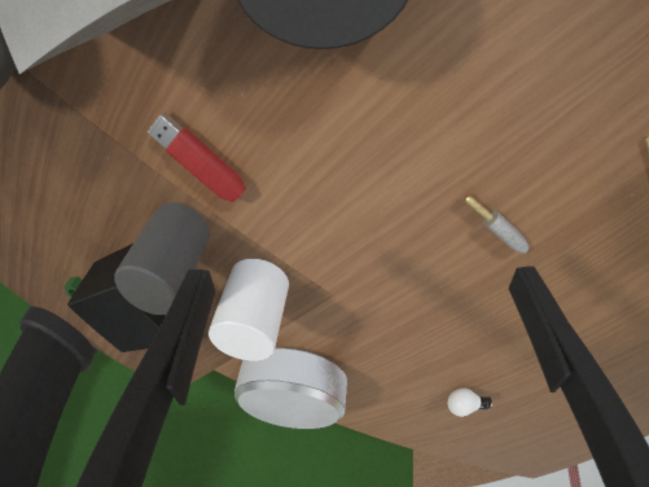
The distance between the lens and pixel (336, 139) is 14.9 cm.
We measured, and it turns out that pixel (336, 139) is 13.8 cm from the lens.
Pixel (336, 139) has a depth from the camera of 13.8 cm.
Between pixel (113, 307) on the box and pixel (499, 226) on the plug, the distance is 19.1 cm.
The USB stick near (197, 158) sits 14 cm from the camera.
